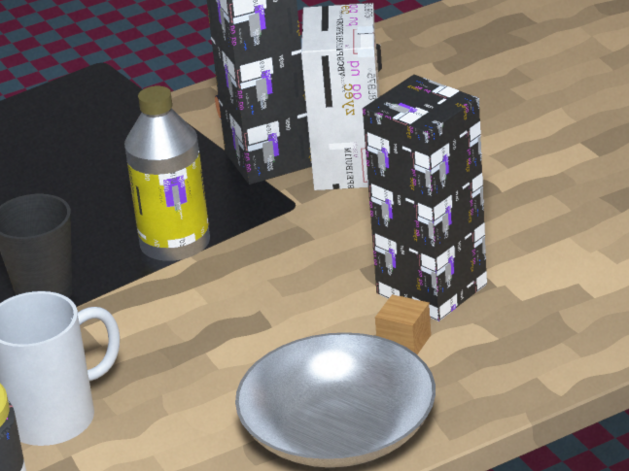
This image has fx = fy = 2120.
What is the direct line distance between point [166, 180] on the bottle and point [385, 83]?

0.38m

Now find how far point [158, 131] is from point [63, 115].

0.33m

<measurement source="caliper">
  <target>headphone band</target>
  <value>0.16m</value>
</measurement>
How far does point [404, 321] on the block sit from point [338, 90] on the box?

0.28m

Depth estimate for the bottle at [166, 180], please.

1.94m

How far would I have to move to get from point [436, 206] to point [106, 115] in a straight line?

0.53m

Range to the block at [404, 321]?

1.82m

